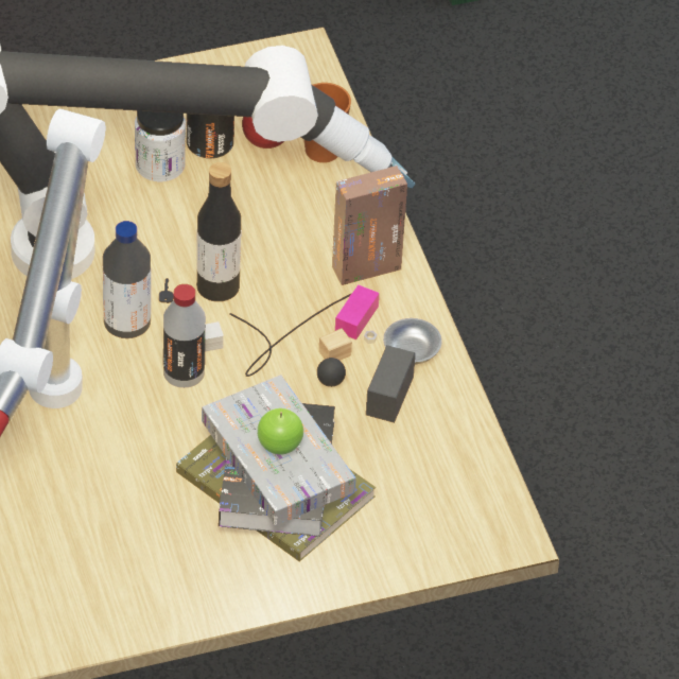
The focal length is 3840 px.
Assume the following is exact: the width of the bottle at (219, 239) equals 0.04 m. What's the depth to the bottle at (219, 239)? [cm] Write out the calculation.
Real span: about 4.0 cm (your figure)
Endpoints: (198, 231), (240, 232)
Span in the image = sqrt((240 - 198)^2 + (232 - 231)^2) = 42 px
Depth = focal length * real span / span in the image = 3840 * 4.0 / 42 = 365.7 cm
